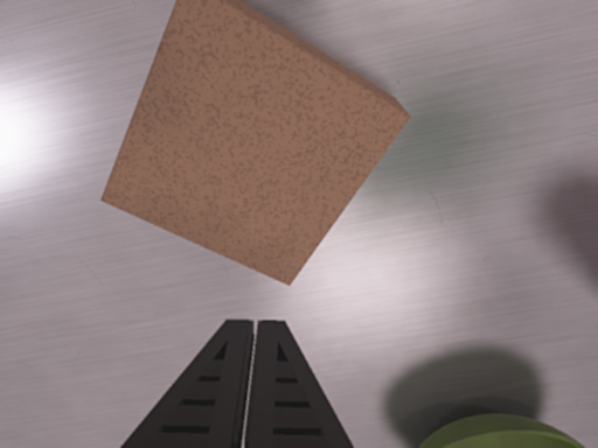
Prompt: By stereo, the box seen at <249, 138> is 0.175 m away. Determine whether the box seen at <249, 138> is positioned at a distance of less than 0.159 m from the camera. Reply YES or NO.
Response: NO

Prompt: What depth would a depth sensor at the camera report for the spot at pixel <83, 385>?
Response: 0.303 m from the camera.

